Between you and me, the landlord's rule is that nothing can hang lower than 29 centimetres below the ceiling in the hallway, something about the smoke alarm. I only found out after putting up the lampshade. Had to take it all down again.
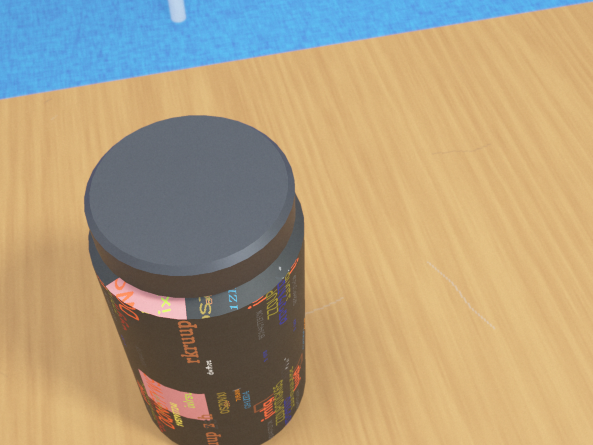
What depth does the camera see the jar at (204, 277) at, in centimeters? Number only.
21.4
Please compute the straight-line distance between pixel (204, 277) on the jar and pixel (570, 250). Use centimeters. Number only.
21.8
